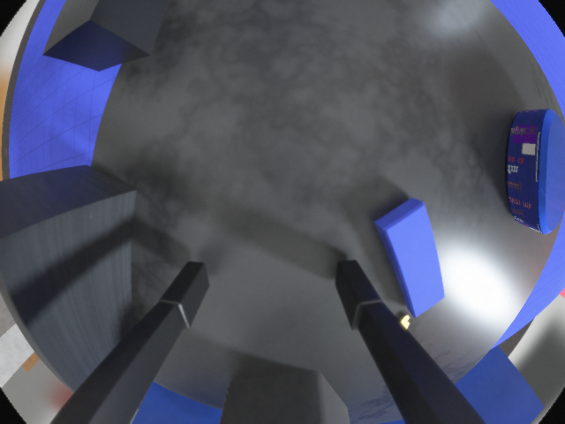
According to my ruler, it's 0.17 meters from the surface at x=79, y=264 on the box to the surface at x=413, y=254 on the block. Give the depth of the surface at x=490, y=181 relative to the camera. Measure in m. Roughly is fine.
0.09
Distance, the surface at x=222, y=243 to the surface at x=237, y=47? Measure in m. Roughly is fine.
0.11
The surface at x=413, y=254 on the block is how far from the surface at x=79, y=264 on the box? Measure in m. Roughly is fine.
0.17
